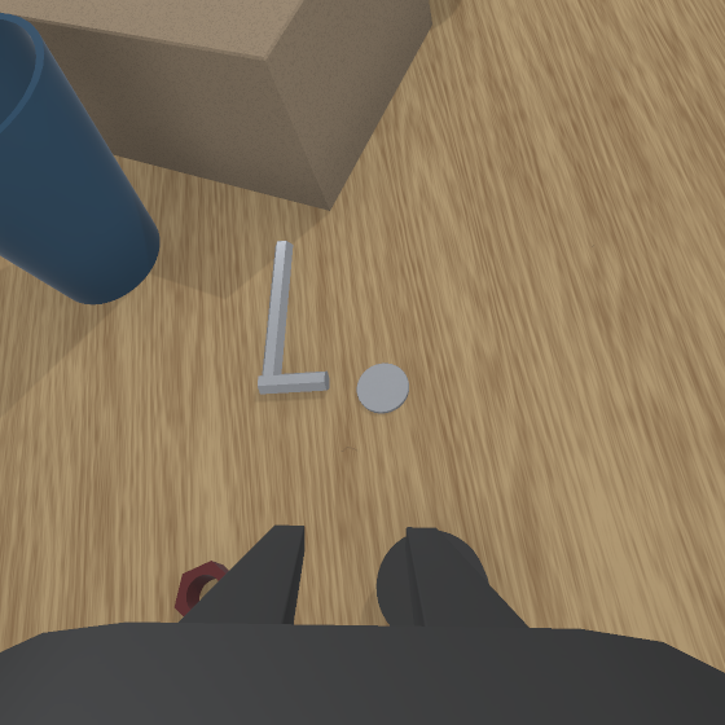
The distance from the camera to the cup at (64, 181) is 0.24 metres.
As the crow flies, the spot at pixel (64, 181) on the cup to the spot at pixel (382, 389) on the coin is 0.136 metres.
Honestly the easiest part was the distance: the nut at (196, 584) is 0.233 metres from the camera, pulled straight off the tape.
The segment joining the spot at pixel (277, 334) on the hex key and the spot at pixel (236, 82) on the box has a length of 0.094 metres.
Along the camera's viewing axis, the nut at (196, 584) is 0.233 metres out.
